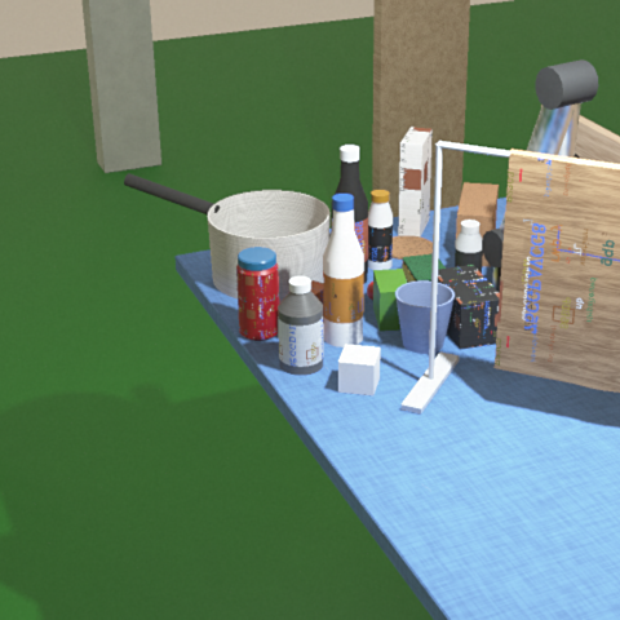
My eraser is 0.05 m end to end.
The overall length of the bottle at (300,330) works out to 0.15 m.
